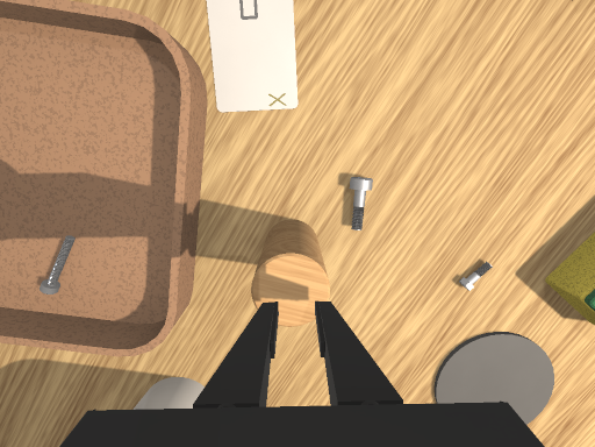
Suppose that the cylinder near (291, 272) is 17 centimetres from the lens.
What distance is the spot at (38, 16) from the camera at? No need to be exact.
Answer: roughly 21 centimetres
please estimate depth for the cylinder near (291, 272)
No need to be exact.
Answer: 17 centimetres
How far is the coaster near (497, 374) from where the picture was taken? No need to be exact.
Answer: roughly 28 centimetres
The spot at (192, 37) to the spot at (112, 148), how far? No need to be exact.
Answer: roughly 10 centimetres
